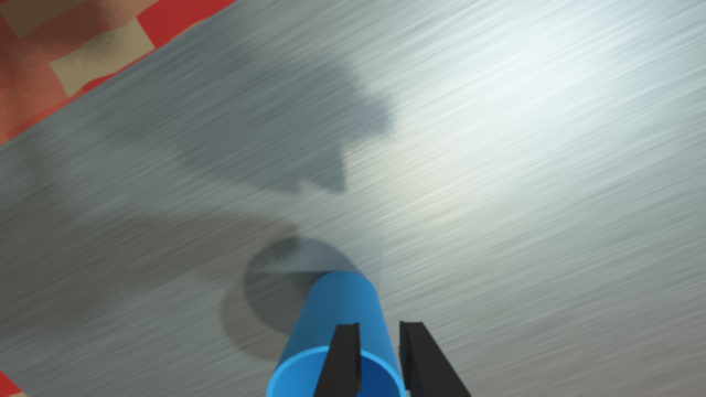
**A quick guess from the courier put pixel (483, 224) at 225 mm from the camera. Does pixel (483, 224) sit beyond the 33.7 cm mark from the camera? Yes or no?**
No.

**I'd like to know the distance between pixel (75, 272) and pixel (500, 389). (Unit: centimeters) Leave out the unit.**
34.1

